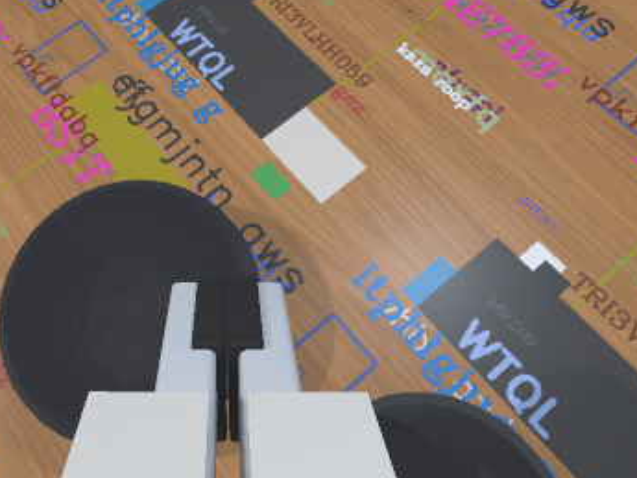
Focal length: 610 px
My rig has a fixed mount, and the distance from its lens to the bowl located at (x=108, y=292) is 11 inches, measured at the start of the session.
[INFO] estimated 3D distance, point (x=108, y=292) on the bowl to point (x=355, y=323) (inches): 4.5
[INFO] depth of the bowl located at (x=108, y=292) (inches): 11
